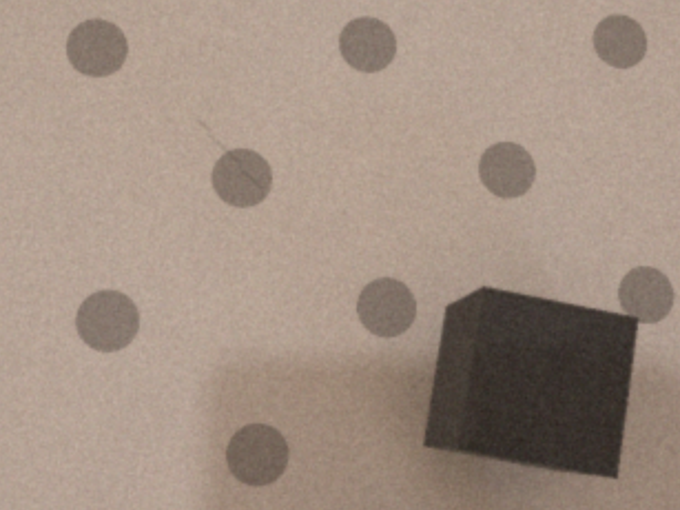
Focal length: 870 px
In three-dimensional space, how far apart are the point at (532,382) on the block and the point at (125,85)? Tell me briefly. About 3.2 in.
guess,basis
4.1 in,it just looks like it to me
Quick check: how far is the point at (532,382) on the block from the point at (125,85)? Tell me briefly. Around 3.2 in, point to point.
